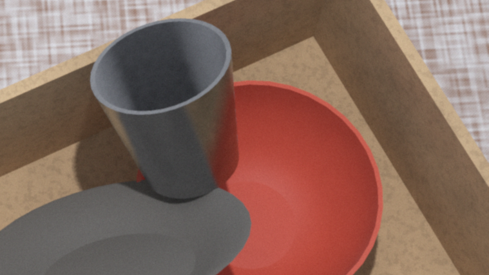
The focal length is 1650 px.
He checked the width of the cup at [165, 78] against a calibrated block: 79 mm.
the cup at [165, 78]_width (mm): 79
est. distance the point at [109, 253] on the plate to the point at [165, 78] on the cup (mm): 118
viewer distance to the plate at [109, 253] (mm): 1024
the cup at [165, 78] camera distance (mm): 1050
